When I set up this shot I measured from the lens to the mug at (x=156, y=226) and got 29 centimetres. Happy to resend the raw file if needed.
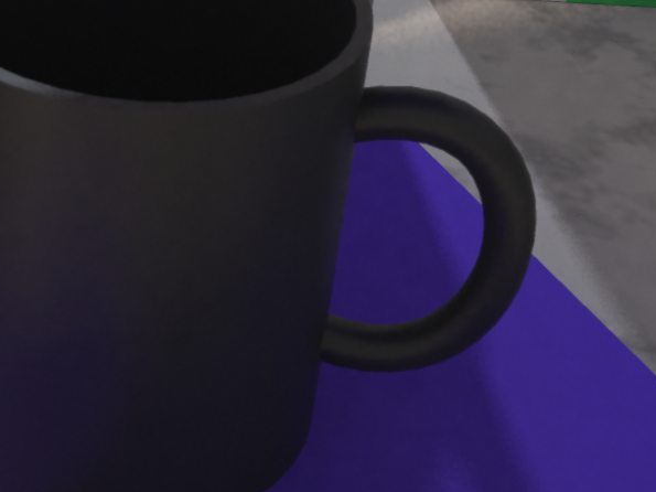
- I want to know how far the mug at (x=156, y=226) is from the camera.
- 29 centimetres.
